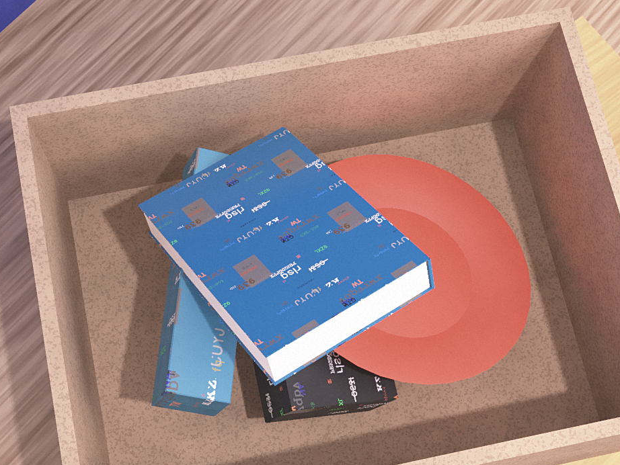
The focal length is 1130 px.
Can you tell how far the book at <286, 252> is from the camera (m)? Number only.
0.737
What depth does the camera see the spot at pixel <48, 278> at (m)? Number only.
0.737
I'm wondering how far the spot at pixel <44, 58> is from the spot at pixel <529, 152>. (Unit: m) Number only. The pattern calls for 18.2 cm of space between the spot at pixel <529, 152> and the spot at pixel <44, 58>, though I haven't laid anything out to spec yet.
0.418
